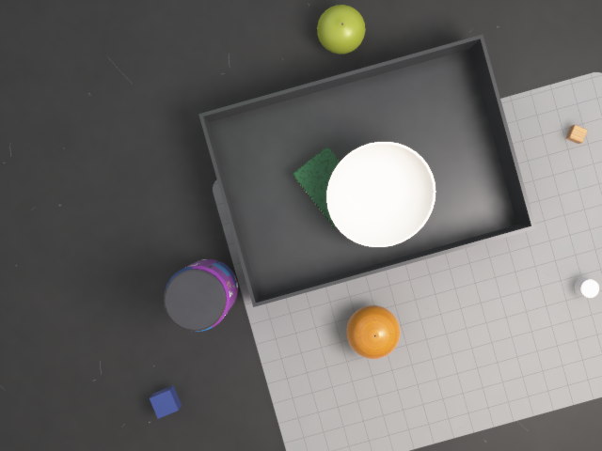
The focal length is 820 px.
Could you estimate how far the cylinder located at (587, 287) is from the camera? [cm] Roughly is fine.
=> The depth is 111 centimeters.
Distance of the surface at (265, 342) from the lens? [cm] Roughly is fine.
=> Close to 114 centimeters.
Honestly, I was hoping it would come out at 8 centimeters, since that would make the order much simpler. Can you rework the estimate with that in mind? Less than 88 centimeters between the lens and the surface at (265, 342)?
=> No.
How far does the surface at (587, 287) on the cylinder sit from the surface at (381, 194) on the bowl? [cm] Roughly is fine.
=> Approximately 31 centimeters.
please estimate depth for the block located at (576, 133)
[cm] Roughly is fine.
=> Looks like 112 centimeters.
